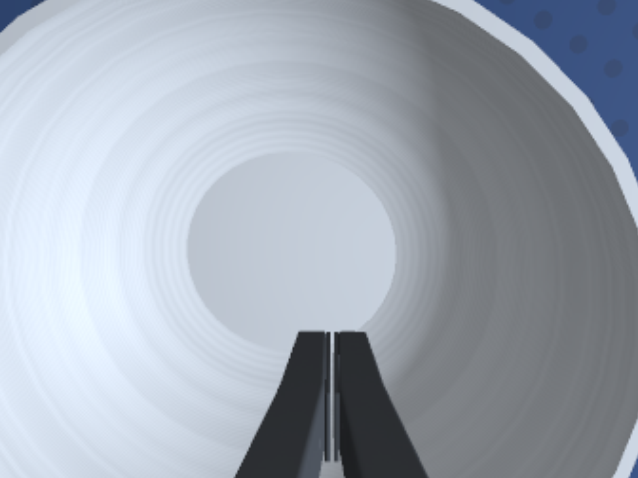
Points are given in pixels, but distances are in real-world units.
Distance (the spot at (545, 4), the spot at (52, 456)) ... 18 centimetres
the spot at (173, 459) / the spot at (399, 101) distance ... 12.2 centimetres
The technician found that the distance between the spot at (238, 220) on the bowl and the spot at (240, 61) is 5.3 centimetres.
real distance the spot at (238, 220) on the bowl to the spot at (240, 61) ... 5.3 centimetres
